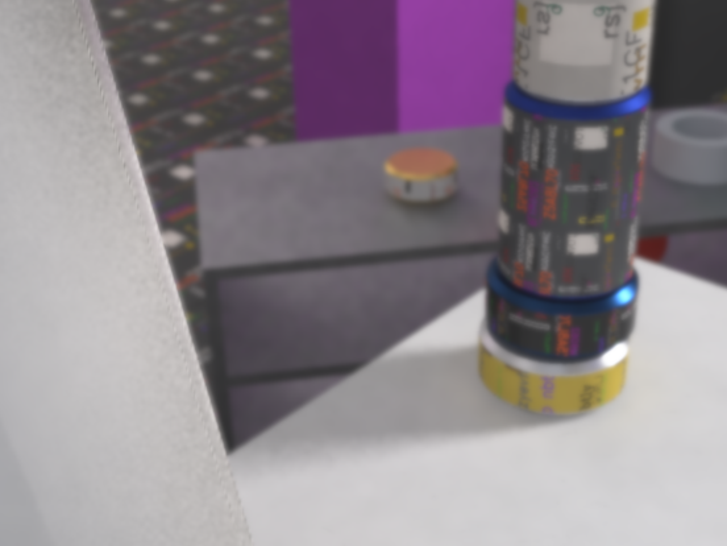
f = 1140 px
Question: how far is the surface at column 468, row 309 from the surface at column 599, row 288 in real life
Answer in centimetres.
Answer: 15

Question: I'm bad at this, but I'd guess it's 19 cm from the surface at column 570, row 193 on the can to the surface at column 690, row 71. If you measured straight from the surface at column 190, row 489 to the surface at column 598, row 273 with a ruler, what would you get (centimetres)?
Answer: 45

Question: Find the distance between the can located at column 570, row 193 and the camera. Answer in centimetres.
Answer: 58

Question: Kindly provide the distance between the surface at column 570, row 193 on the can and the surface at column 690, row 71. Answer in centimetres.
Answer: 291

